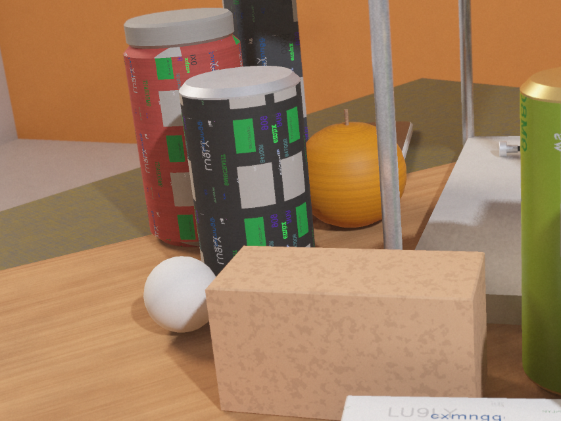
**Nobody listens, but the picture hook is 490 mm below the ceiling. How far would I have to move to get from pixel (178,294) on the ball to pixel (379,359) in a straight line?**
129 mm

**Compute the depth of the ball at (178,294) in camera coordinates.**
458 mm

